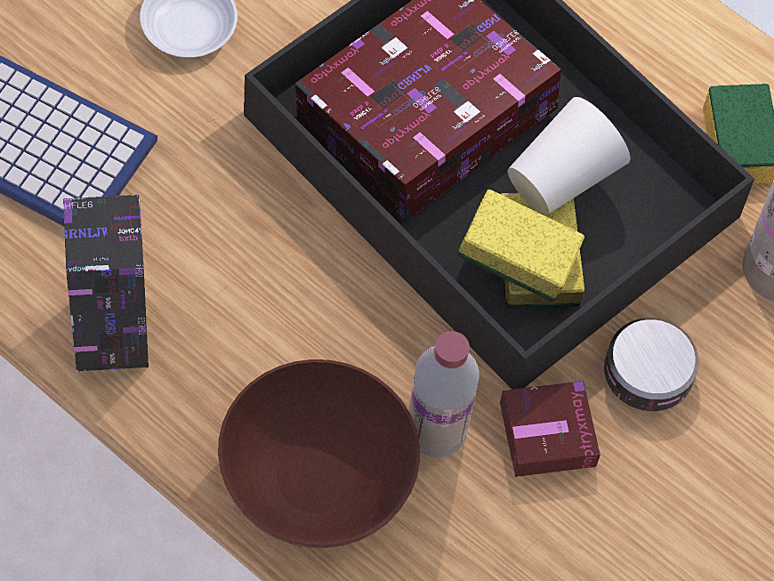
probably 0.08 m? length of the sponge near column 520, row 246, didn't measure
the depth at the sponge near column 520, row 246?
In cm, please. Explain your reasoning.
True size ~ 10.1 cm
Edge pixels: (472, 221), (569, 269)
Size in pixels = sqrt((569 - 472)**2 + (269 - 221)**2) = 108 px
Focal length ~ 2490 px
Depth = focal length * true size / size in pixels = 2490 * 10.1 / 108 = 232.9 cm
